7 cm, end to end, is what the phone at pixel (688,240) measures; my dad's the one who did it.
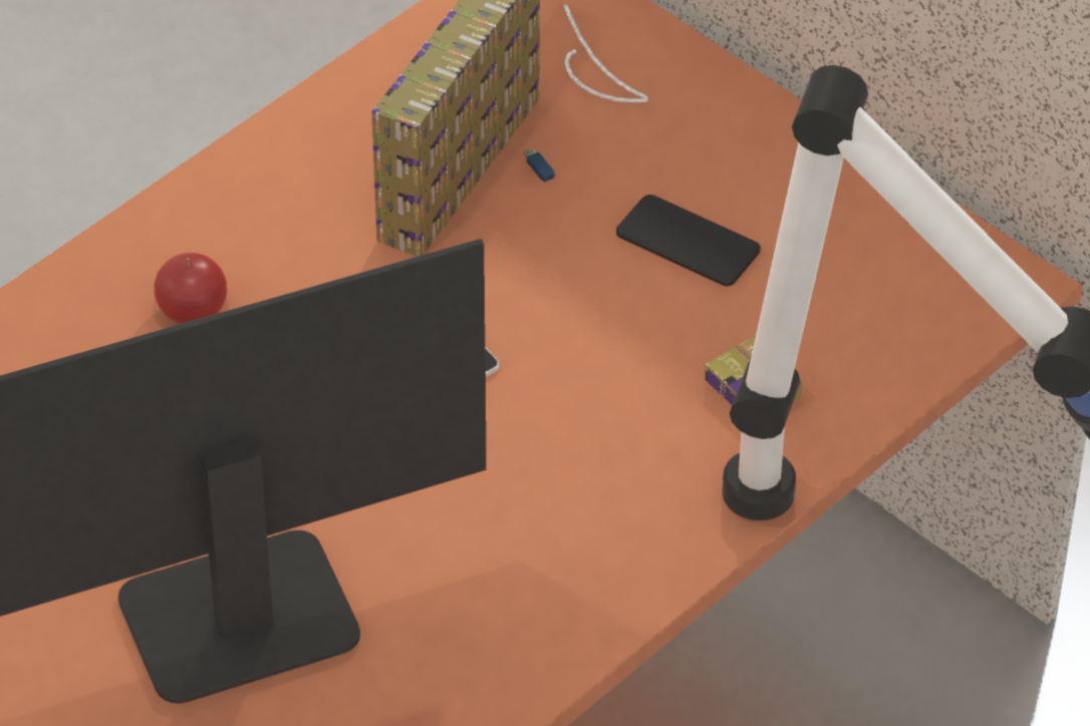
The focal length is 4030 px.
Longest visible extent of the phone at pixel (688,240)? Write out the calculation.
Physical size = 7.0 cm (from the question)
Answer: 7.0 cm
